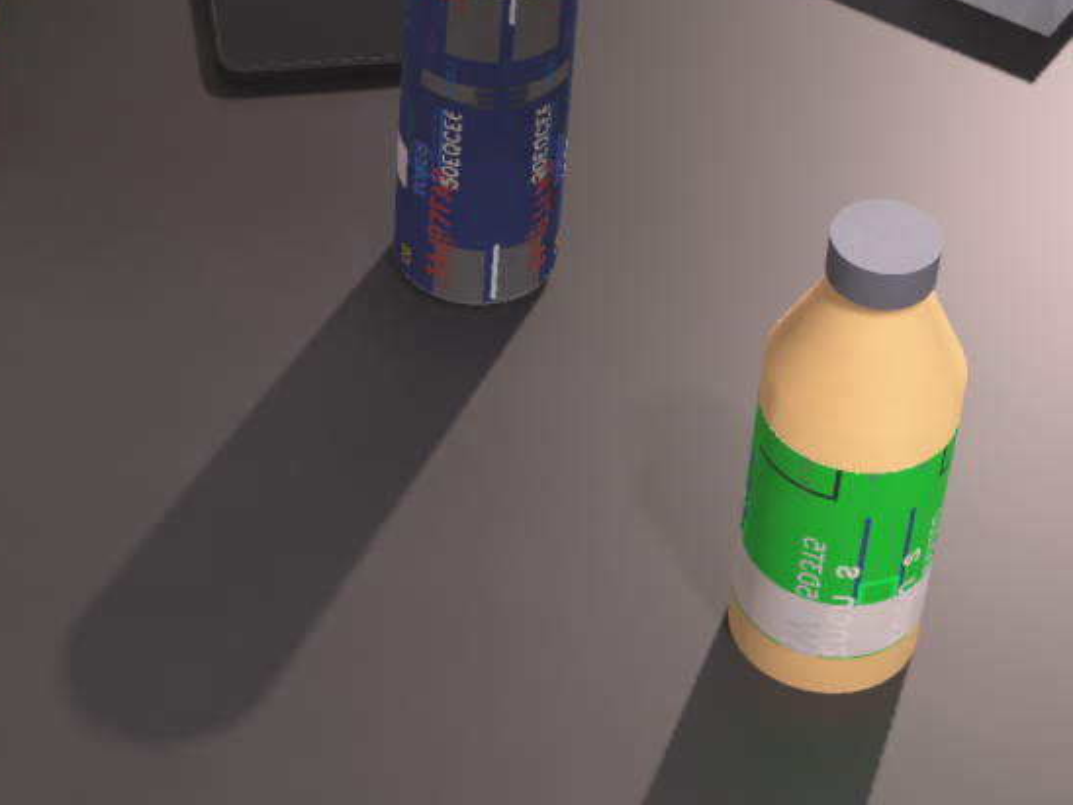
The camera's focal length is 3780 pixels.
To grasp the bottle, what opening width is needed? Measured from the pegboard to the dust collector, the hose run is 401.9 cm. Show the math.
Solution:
Distance from the camera: about 104.7 cm
Edge pixels: (753, 429), (951, 461)
Apparent span = sqrt((951 - 753)^2 + (461 - 429)^2) = 201 px
Physical span = distance from the camera * apparent span / focal length = 104.7 * 201 / 3780 = 5.6 cm
